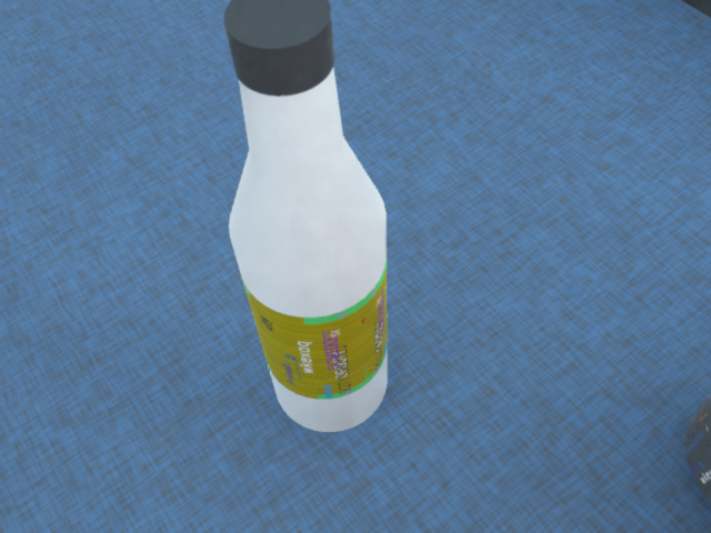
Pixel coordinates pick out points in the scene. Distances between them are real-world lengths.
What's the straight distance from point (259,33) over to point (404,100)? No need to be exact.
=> 32 cm.
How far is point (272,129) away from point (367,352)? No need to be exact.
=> 13 cm.
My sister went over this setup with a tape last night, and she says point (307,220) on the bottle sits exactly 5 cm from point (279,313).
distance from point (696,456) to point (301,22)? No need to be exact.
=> 26 cm.
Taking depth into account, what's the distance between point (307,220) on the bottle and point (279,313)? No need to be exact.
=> 5 cm.
